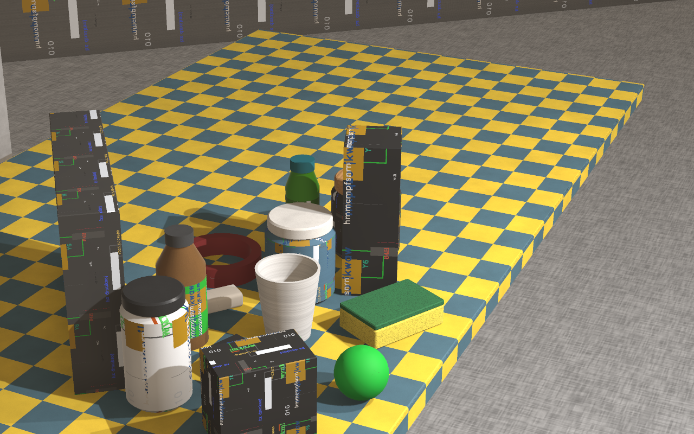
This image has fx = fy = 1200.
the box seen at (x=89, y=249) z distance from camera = 113.6 cm.
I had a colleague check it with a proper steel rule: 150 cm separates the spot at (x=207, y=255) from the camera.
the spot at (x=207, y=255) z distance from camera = 150 cm.
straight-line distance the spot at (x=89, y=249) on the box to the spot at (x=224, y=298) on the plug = 25 cm.
